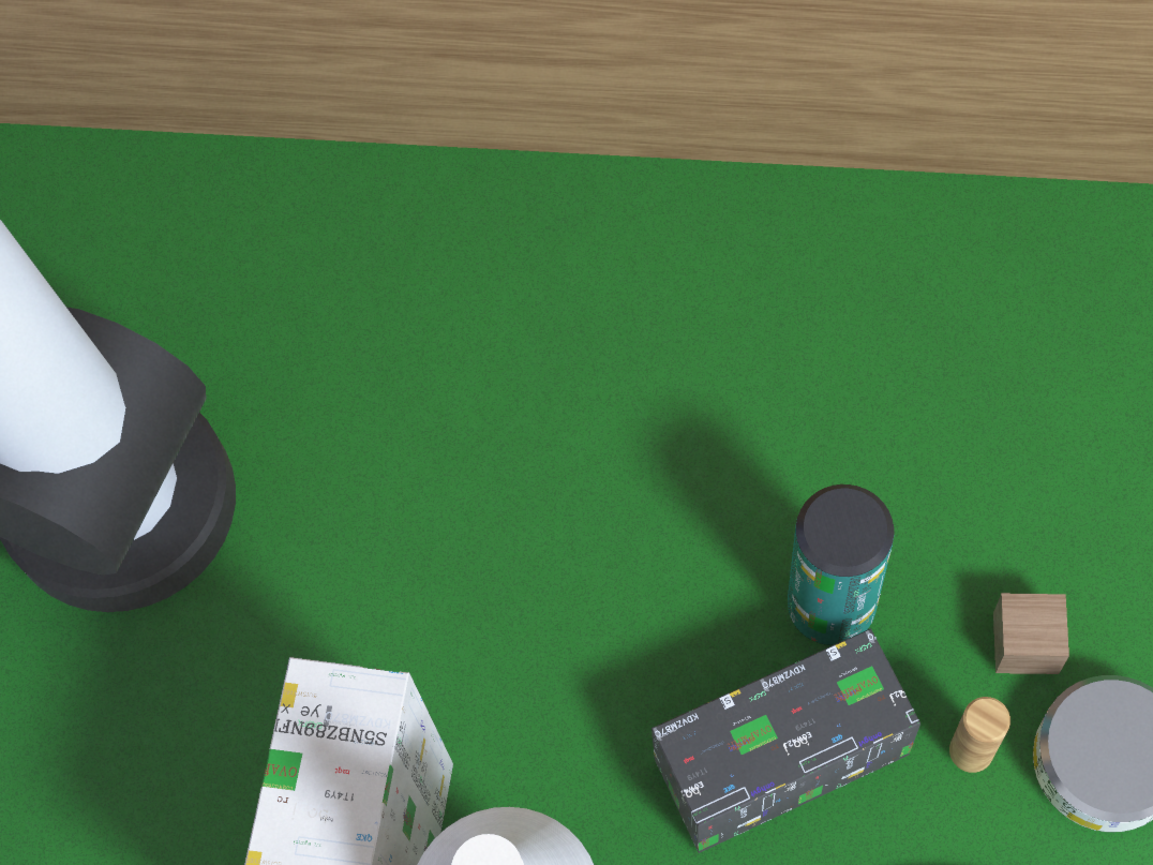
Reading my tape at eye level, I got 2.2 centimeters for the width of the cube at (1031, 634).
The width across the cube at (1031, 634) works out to 2.2 centimeters.
